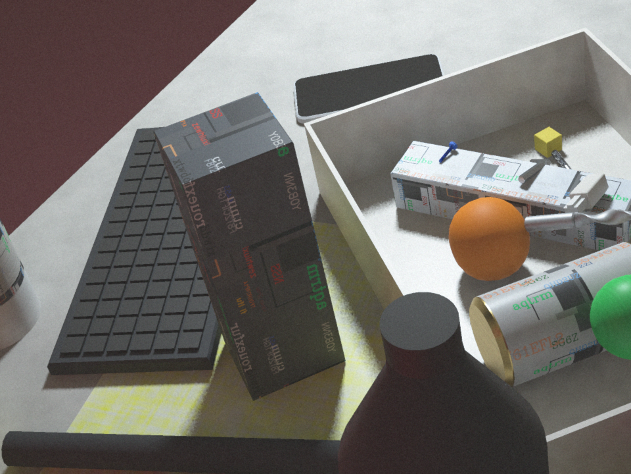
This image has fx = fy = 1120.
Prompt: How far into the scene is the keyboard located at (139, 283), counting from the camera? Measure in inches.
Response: Close to 35.9 in.

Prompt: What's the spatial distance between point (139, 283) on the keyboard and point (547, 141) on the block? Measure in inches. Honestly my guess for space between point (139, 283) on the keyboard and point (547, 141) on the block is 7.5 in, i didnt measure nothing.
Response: Estimated: 14.2 in.

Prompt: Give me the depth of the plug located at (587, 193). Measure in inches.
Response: Around 32.6 in.

